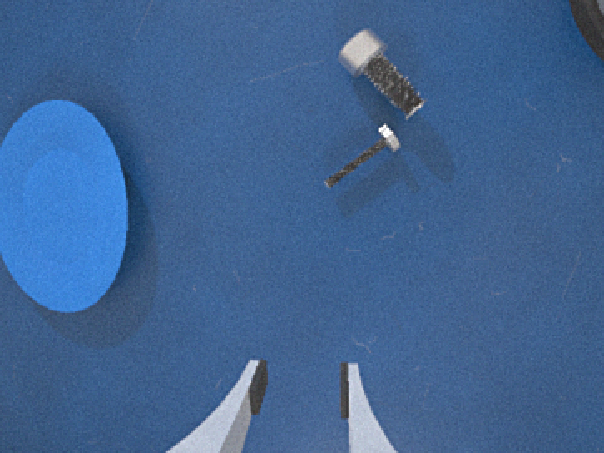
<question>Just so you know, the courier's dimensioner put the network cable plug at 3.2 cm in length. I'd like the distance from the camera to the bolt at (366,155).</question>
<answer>around 19.1 cm</answer>
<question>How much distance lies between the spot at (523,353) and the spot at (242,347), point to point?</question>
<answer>around 18 cm</answer>
